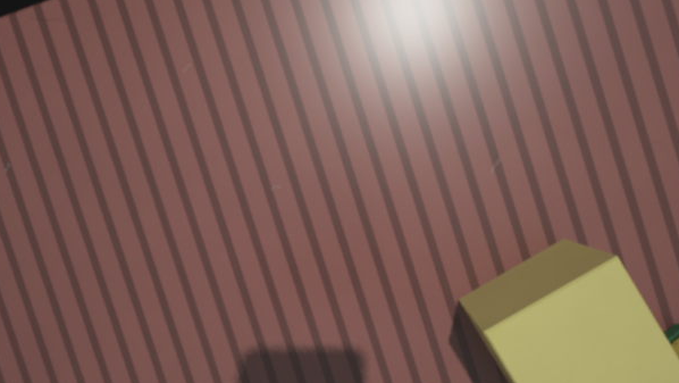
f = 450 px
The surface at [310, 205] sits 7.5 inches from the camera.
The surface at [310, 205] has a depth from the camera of 7.5 inches.
